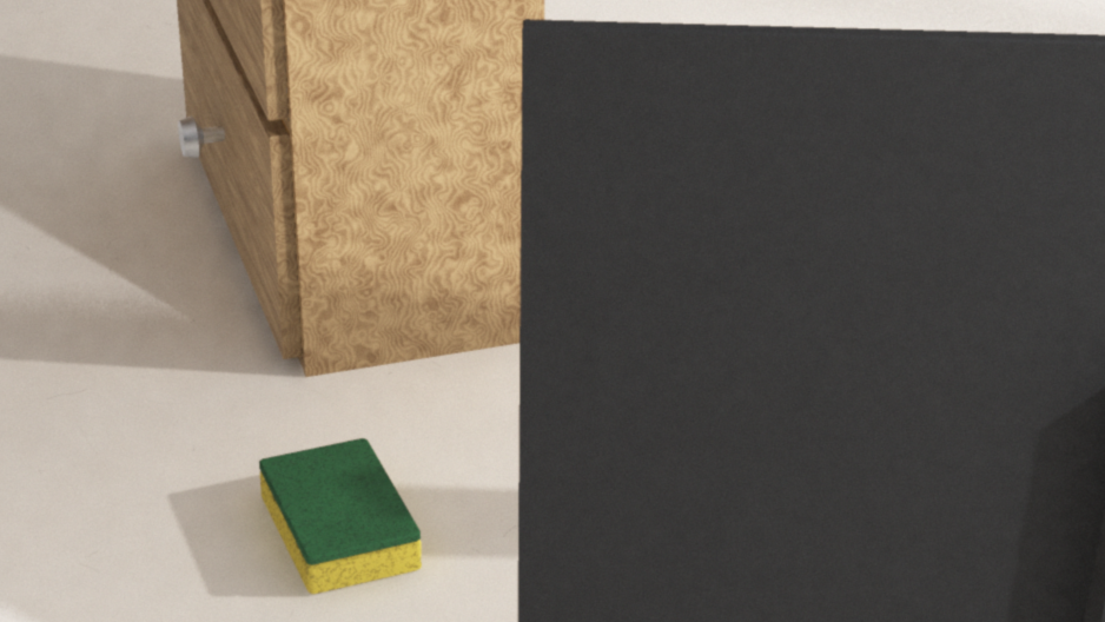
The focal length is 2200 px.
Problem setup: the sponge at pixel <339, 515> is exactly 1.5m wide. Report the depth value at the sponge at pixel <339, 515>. 1.21m
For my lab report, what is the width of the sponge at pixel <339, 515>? About 0.07m, going by the photo. Is 1.5m a typo?
